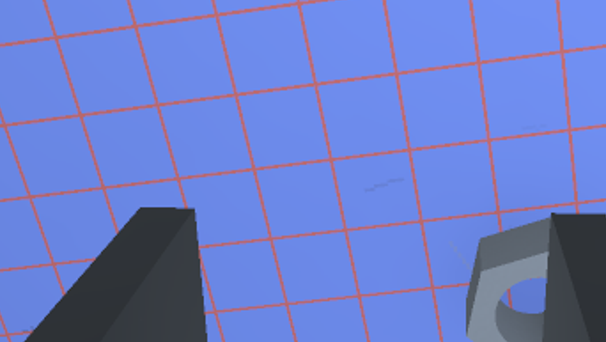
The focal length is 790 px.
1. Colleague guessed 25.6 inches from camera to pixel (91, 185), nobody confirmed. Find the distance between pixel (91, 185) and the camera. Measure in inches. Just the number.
5
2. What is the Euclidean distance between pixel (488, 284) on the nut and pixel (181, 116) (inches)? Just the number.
2
